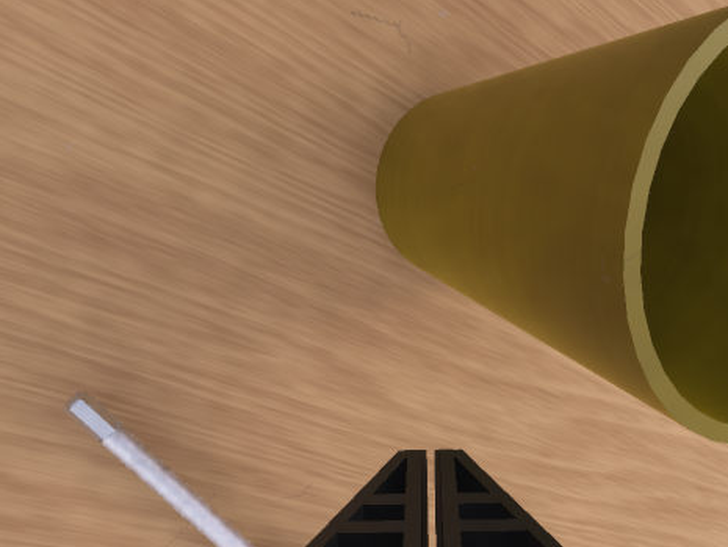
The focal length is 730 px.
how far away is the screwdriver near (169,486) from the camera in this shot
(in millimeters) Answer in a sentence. Its depth is about 159 mm.
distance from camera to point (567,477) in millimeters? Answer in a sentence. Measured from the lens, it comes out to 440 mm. The stated value is 440 mm.
